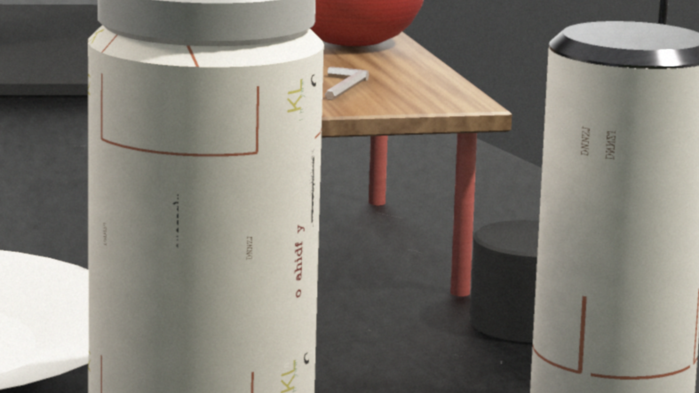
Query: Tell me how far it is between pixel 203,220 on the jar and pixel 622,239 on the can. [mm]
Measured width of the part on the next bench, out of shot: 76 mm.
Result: 130
